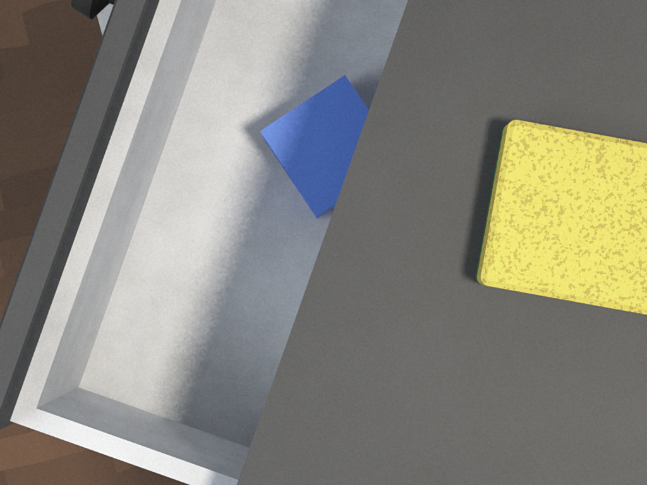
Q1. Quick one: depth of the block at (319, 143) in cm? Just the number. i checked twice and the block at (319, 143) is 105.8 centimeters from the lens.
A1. 105.8

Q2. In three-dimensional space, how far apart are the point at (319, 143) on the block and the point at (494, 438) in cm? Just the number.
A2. 24.6

